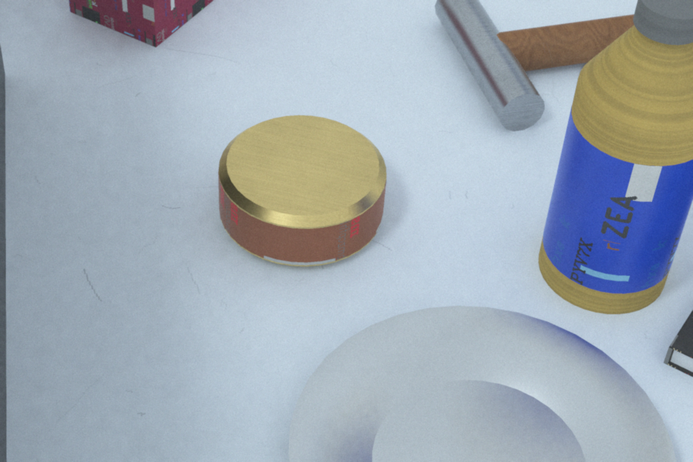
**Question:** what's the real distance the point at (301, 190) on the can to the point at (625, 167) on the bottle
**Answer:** 159 millimetres

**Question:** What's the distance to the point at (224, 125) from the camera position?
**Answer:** 724 millimetres

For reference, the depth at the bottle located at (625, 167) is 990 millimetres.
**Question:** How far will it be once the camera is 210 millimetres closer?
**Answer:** 780 millimetres

